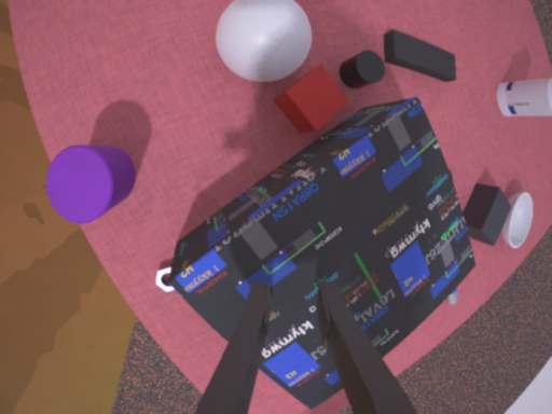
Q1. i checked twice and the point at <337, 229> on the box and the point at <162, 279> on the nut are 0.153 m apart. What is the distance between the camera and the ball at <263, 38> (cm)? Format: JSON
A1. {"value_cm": 15.4}

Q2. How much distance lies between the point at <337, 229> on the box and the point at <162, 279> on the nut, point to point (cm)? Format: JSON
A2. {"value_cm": 15.3}

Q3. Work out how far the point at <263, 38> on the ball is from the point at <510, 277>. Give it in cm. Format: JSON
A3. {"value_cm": 222.8}

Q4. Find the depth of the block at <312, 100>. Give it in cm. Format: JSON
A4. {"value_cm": 19.8}

